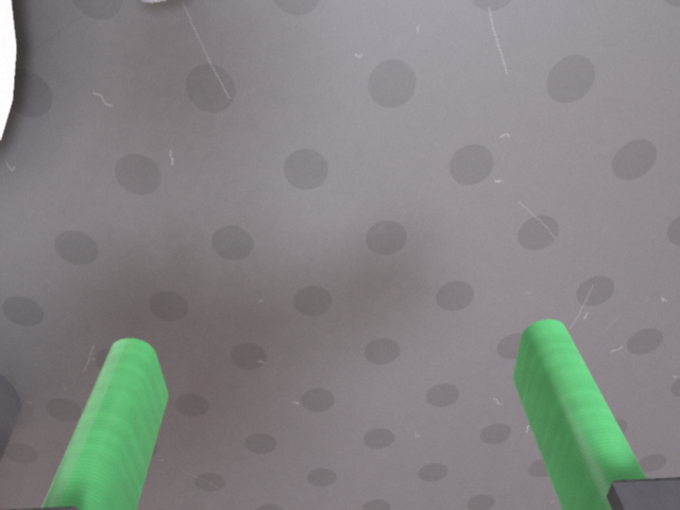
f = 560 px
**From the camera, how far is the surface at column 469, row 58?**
about 18.7 centimetres

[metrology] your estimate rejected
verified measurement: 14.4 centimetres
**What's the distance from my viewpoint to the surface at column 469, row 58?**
14.4 centimetres

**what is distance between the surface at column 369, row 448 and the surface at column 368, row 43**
about 15.9 centimetres

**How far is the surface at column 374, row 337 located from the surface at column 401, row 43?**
about 9.9 centimetres

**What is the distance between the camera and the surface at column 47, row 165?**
about 15.5 centimetres

